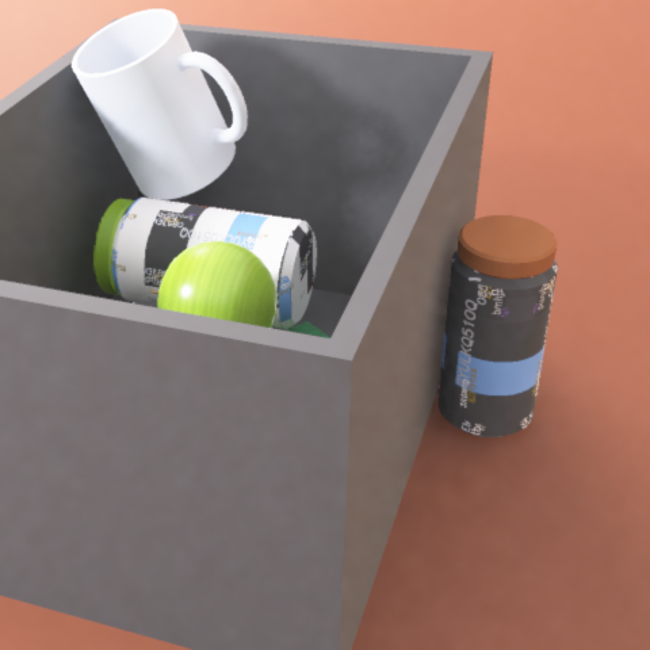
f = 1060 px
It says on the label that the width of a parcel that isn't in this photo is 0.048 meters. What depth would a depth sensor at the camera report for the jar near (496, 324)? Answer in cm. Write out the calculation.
True span ≈ 6.5 cm
Endpoints: (447, 318), (545, 334)
Span in pixels = √((545 − 447)² + (334 − 318)²) = 99 px
Distance = focal length × true span ÷ span in pixels = 1060 × 6.5 ÷ 99 = 69.6 cm
